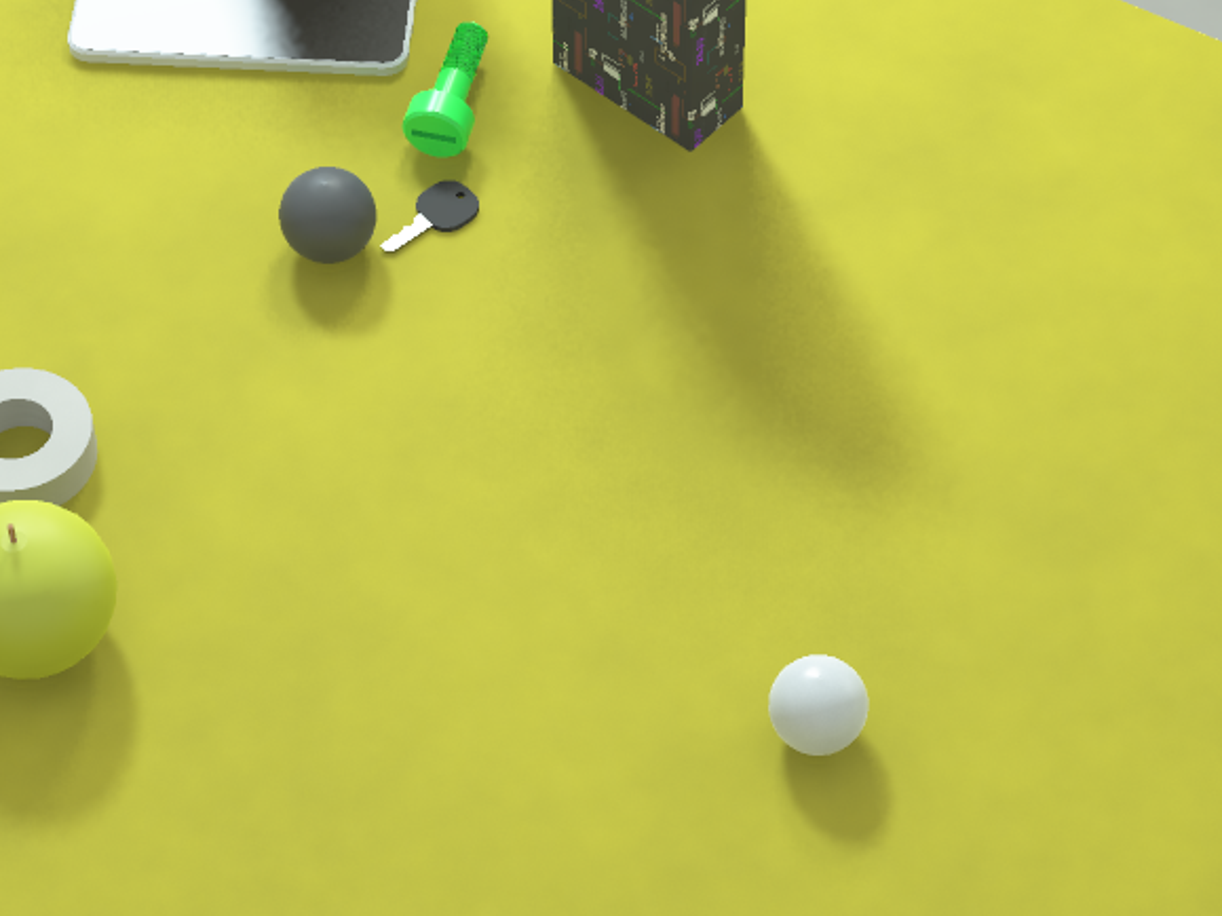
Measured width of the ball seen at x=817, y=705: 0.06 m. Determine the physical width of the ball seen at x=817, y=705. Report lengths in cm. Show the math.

Actual size ~ 6.0 cm (from the question)
Answer: 6.0 cm
